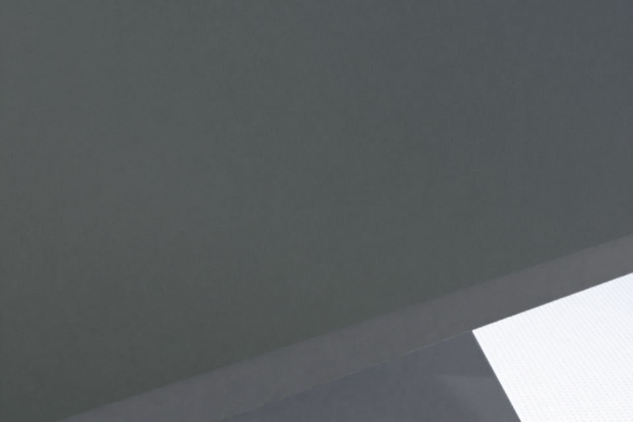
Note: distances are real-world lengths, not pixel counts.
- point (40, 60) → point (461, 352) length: 276mm
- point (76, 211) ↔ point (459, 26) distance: 91mm
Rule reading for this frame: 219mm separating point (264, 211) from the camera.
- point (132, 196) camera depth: 199mm
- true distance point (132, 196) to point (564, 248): 123mm
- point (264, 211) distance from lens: 219mm
